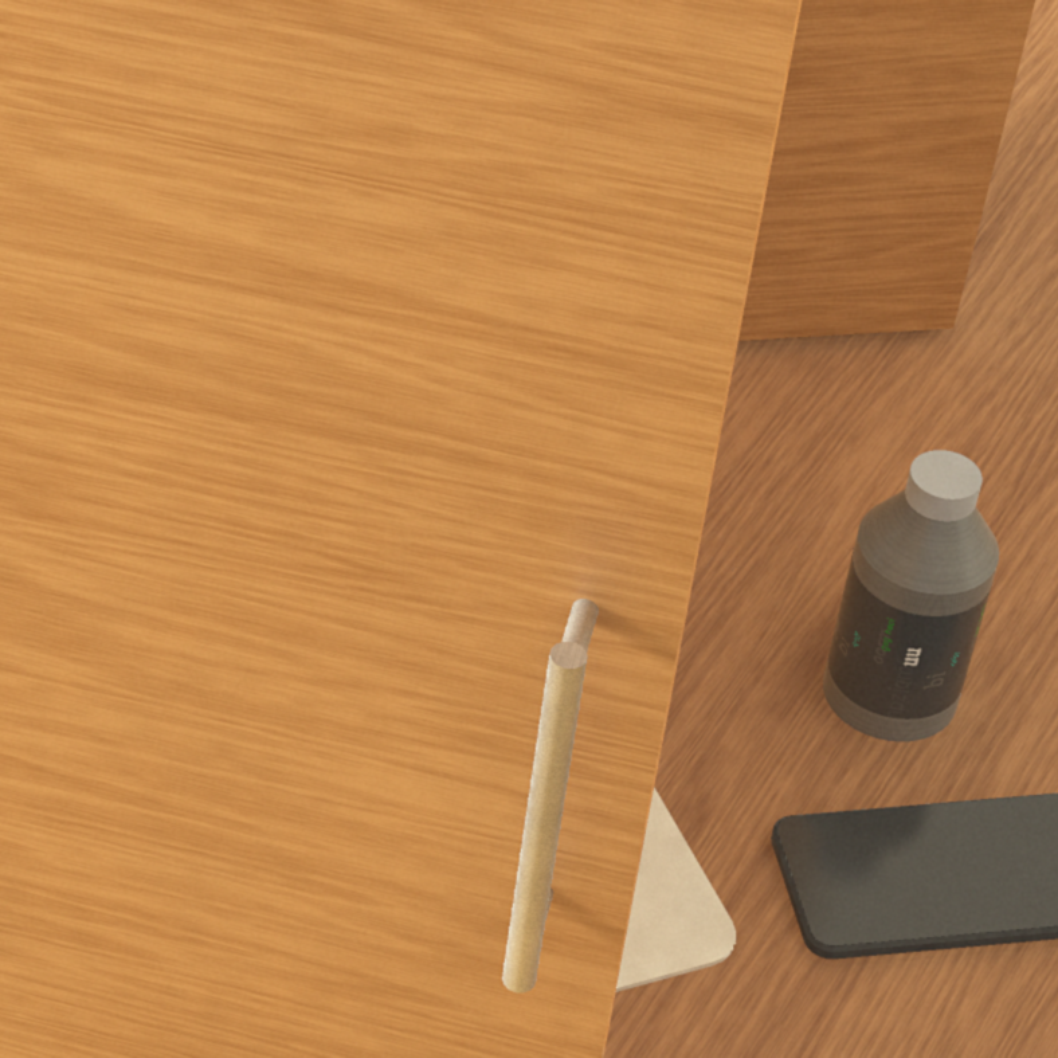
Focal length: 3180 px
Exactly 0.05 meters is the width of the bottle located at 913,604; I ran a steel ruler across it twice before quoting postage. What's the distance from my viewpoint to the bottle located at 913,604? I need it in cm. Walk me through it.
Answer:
True size ≈ 5.0 cm (your figure)
Endpoints: (846, 578), (982, 612)
Size in pixels = √((982 − 846)² + (612 − 578)²) = 140 px
Distance from the camera = focal length × true size ÷ size in pixels = 3180 × 5.0 ÷ 140 = 113.6 cm
